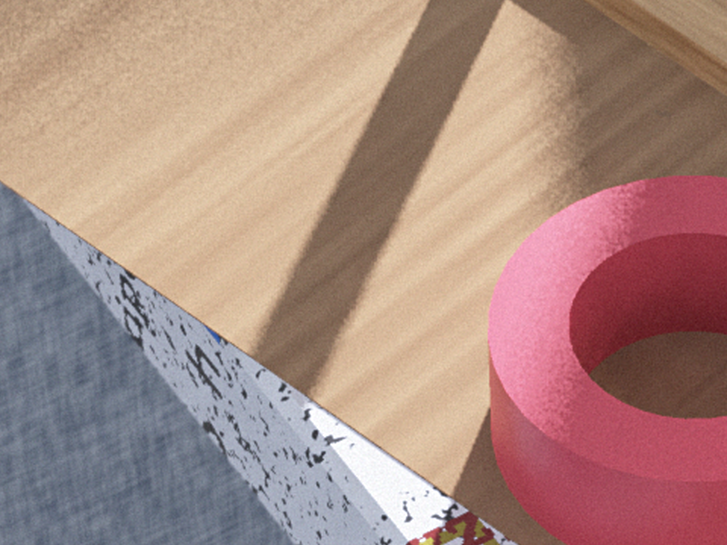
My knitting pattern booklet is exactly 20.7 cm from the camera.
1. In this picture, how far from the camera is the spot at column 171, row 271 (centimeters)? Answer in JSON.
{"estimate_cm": 69.5}
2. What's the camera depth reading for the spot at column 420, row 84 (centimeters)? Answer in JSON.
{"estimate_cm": 71.7}
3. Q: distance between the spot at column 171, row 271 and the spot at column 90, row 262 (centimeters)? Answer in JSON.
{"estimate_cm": 3.5}
